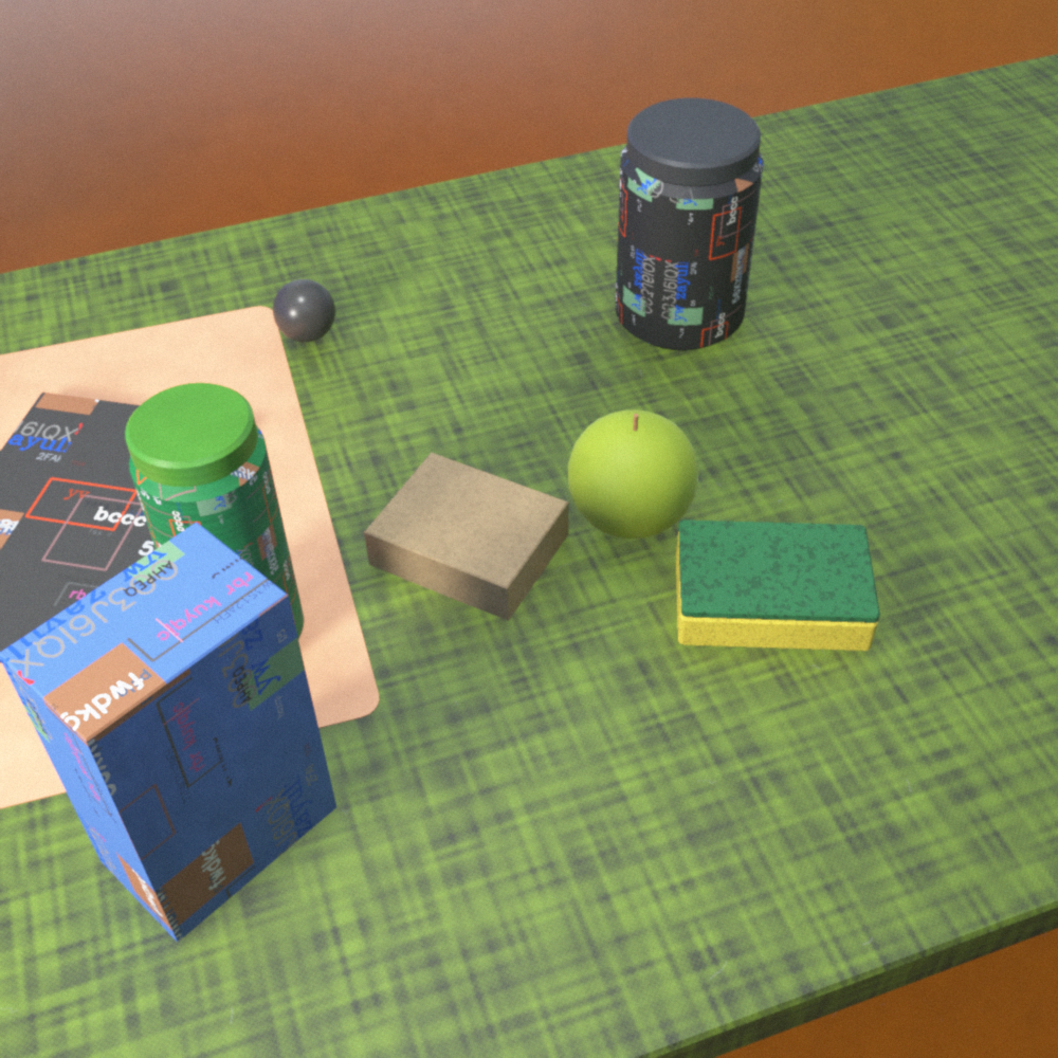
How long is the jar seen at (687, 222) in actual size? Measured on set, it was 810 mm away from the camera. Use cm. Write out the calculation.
Depth ≈ 81.0 cm (from the question)
Edge pixels: (684, 349), (694, 98)
Size in the image = √((694 - 684)² + (349 - 98)²) = 251 px
Focal length ≈ 1320 px
Physical size = depth · size in the image / focal length = 81.0 · 251 / 1320 = 15.4 cm
